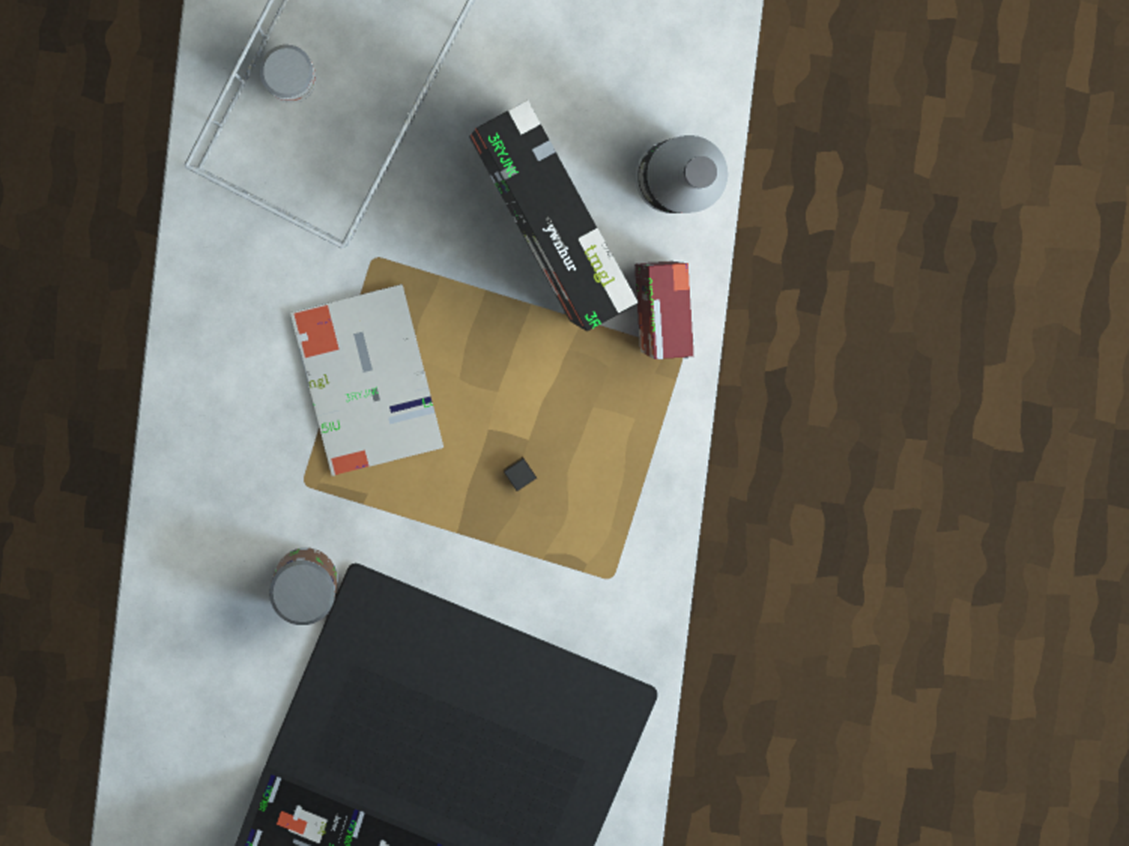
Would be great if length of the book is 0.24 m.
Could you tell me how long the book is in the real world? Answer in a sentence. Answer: I'd say 0.17 m.
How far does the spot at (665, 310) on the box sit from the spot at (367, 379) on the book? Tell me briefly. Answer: About 0.34 m.
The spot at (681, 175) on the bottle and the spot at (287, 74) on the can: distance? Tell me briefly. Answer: 0.41 m or so.
